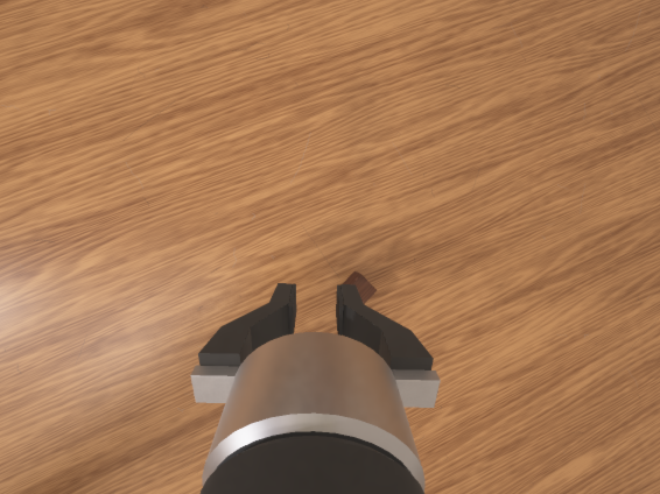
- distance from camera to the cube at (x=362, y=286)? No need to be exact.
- The cube at (x=362, y=286) sits about 9 inches away.
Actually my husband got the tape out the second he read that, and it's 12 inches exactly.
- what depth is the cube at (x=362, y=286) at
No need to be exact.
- The depth is 12 inches.
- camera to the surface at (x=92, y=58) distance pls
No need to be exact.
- That's 11 inches.
